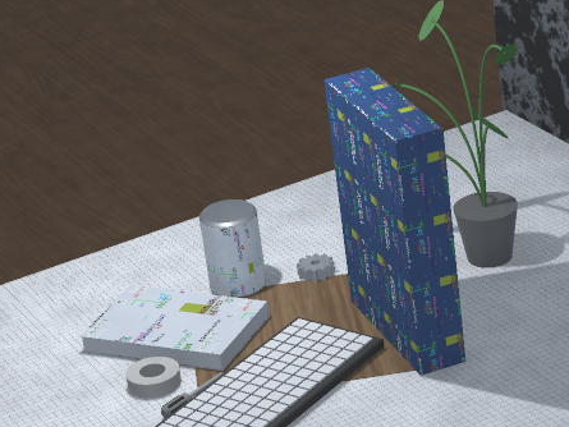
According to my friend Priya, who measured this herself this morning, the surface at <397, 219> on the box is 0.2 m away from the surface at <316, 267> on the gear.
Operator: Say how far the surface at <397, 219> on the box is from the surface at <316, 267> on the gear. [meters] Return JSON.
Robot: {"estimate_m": 0.2}
